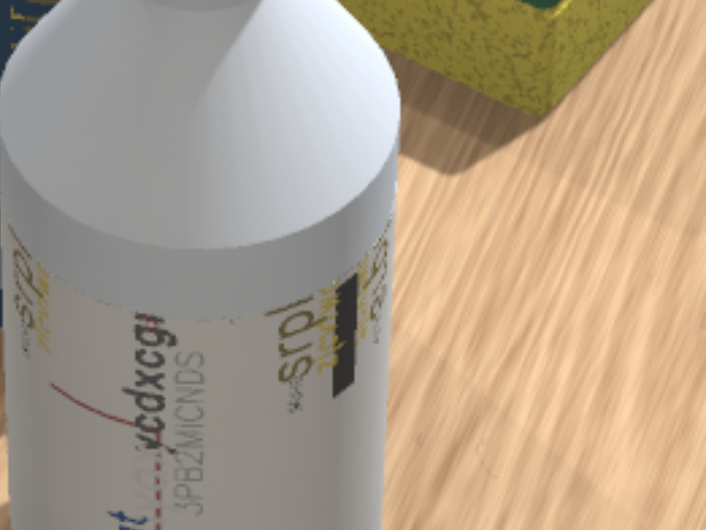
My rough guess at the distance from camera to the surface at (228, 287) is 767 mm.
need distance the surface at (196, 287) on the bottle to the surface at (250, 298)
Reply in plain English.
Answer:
The direct distance between the surface at (196, 287) on the bottle and the surface at (250, 298) works out to 10 mm.
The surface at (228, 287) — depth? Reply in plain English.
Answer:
The depth of the surface at (228, 287) is 880 mm.
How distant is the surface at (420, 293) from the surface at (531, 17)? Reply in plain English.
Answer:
Taking depth into account, the surface at (531, 17) and the surface at (420, 293) are 61 mm apart.
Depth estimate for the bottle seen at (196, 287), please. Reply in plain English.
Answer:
The z-distance from the camera to the bottle seen at (196, 287) is 880 mm.
